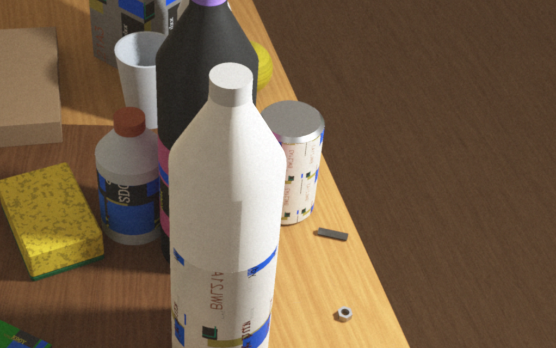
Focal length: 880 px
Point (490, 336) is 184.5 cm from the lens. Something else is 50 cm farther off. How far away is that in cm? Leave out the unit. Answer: 234.5
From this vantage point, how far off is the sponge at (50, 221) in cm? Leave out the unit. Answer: 86.7
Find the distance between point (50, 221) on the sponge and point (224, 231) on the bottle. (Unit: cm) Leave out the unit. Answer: 28.3
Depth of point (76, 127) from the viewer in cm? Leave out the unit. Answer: 103
